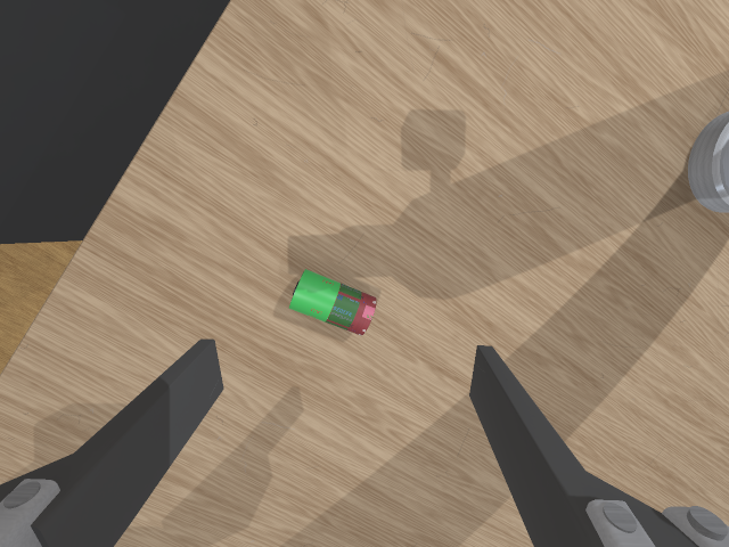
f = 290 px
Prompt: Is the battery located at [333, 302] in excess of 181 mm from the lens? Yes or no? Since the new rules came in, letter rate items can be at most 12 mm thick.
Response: yes

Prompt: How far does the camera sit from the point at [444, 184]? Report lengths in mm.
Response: 243

